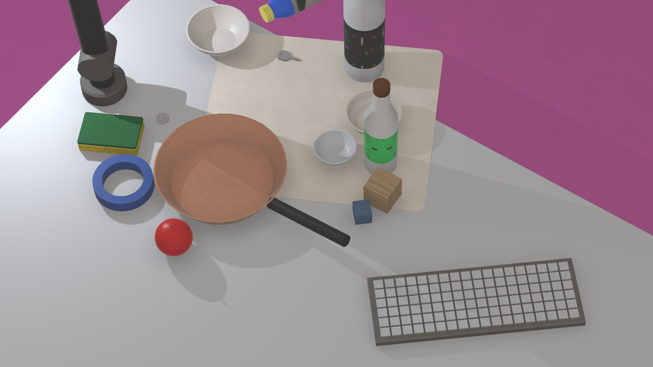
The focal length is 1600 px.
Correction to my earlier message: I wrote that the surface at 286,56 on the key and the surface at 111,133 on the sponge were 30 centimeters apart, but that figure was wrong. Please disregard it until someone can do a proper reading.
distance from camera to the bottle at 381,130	279 centimeters
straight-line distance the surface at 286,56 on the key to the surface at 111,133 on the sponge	38 centimeters
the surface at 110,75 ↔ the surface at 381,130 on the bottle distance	53 centimeters
